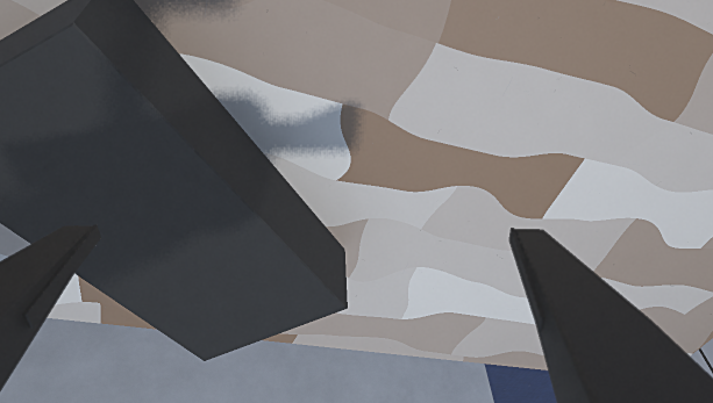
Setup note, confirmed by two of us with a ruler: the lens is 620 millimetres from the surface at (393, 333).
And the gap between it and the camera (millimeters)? 620 millimetres.
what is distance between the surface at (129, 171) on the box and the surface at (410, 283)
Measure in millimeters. 308 millimetres.
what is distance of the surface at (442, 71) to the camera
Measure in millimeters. 384 millimetres.
